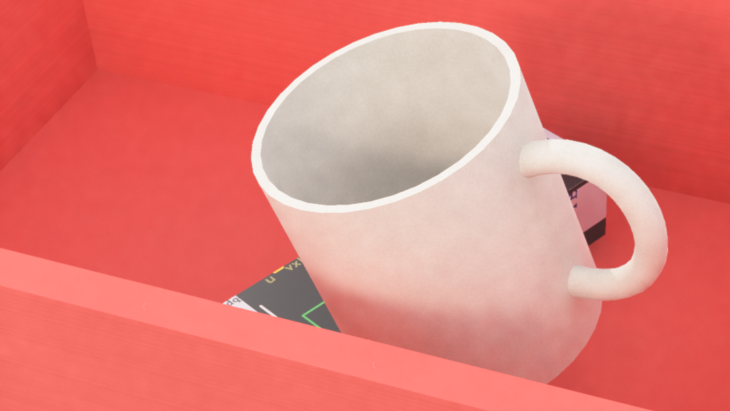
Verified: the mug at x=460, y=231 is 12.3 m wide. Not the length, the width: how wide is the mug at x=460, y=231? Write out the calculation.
12.3 m can't be right, so I'll go by the picture.
Depth ≈ 52.5 cm
Edges: (309, 68), (581, 349)
Apparent span = sqrt((581 - 309)^2 + (349 - 68)^2) = 391 px
Focal length ≈ 1660 px
Real span = depth * apparent span / focal length = 52.5 * 391 / 1660 = 12.4 cm
